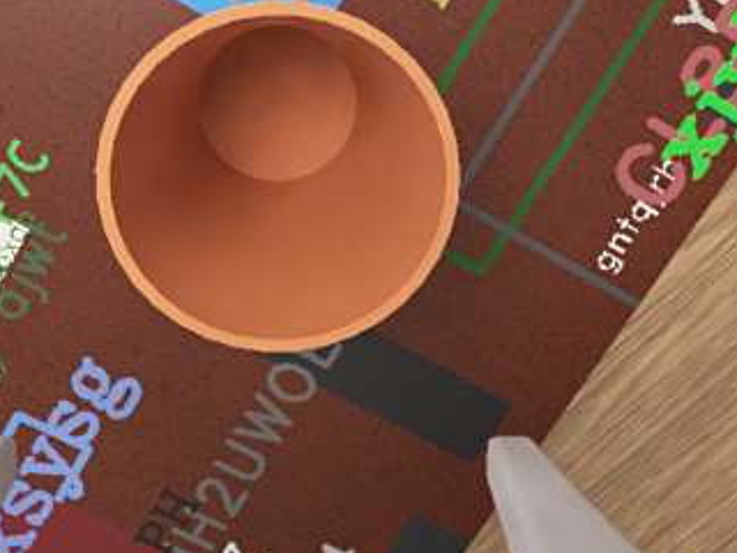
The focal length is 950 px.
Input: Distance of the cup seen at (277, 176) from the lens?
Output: ~322 mm.
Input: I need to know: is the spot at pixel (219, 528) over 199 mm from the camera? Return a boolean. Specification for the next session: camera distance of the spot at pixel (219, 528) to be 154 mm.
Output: True.
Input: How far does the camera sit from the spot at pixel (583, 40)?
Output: ~319 mm.
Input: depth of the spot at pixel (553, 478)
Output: ~132 mm.
